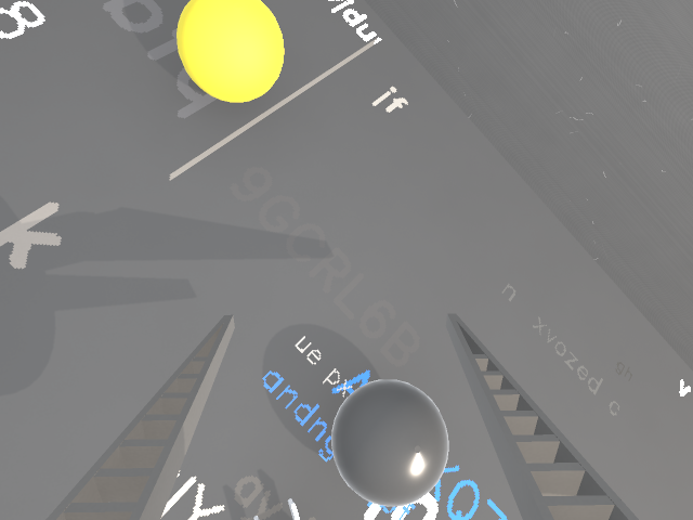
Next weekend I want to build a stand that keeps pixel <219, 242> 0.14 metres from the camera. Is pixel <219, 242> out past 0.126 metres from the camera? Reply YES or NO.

YES

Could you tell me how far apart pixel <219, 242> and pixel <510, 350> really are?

~0.149 metres

